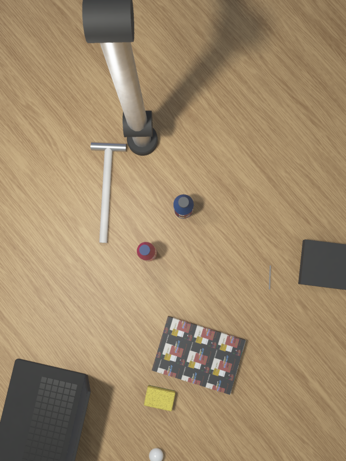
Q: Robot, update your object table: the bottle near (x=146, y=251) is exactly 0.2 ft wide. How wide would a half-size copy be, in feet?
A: 0.1 ft
